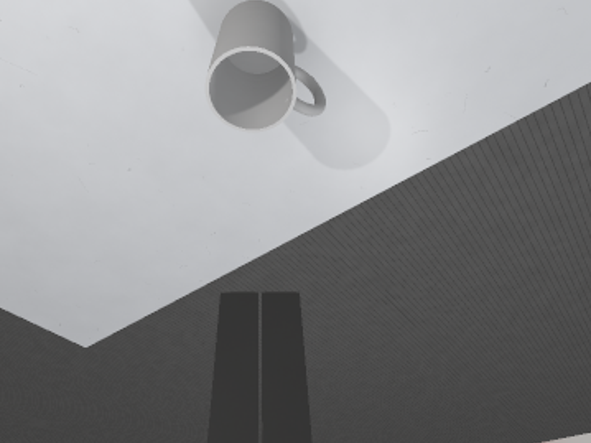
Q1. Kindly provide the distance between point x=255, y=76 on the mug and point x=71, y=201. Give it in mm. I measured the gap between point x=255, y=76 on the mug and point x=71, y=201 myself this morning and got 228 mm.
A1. 228 mm.

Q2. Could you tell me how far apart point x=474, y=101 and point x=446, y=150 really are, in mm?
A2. 48 mm.

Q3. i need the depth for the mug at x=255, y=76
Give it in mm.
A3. 308 mm.

